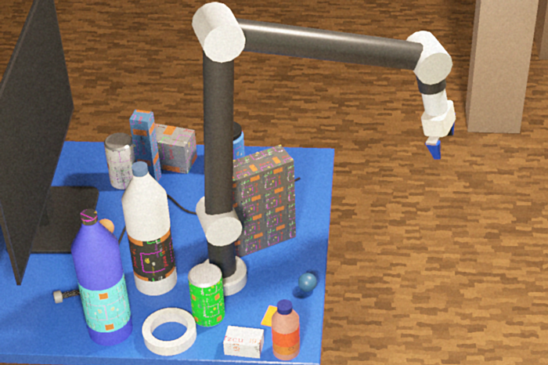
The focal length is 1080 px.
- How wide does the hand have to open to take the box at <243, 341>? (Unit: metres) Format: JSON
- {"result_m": 0.07}
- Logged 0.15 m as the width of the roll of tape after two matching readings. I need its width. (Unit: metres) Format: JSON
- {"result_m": 0.15}
